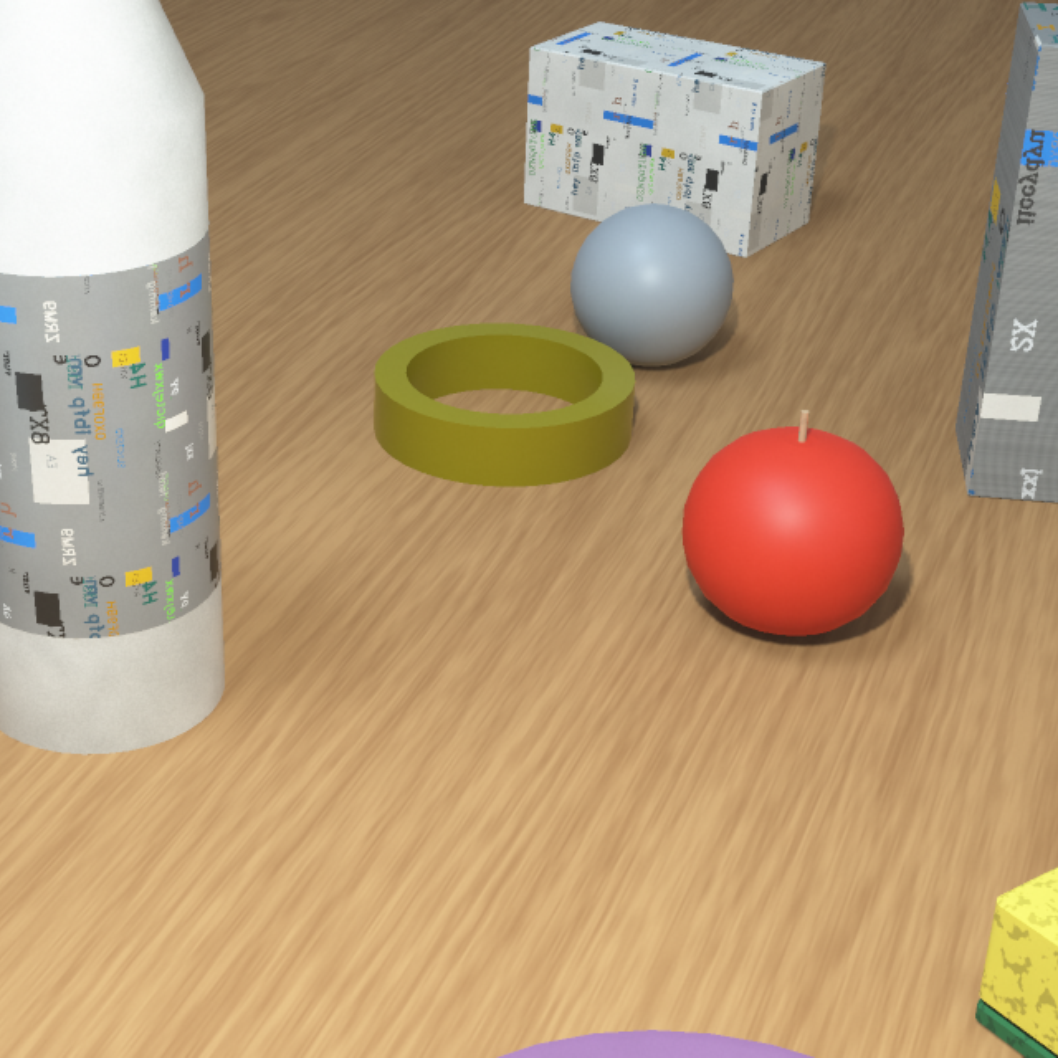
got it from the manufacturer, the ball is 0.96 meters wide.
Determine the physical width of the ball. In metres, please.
It looks closer to 0.064 meters, so I'd double-check that 0.96 meters.
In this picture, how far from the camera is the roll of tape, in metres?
Around 0.745 meters
